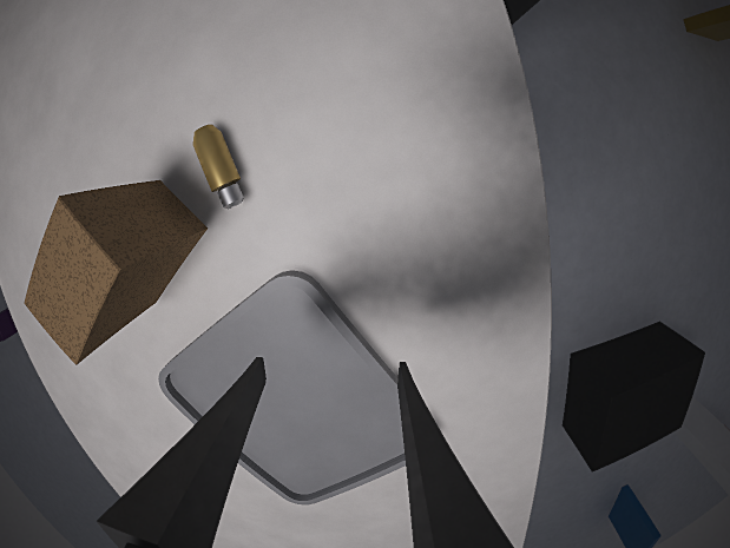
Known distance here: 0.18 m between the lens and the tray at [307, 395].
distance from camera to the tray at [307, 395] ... 0.18 m
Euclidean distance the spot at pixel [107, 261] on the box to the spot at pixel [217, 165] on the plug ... 0.064 m
